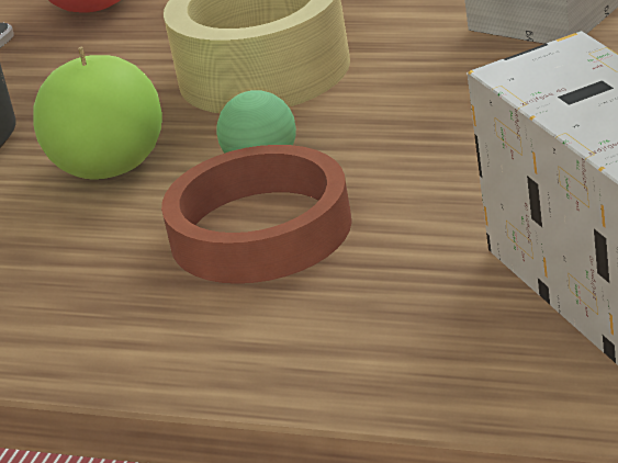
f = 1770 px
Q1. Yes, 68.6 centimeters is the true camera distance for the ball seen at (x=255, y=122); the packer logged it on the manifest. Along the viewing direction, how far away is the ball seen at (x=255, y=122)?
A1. 68.6 centimeters

